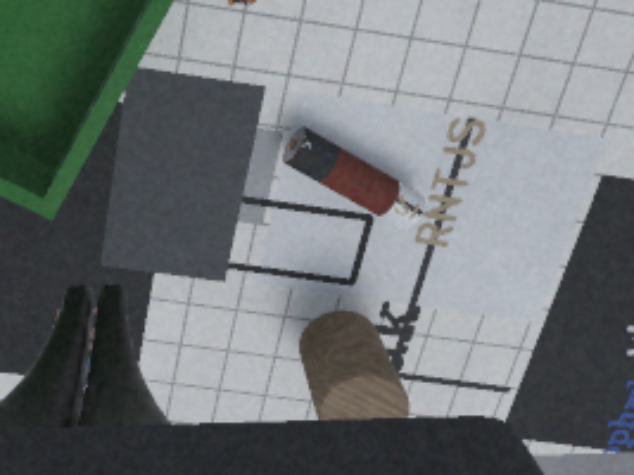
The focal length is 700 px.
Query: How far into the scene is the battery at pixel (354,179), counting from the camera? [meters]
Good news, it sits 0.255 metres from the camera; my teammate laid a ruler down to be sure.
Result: 0.255 metres
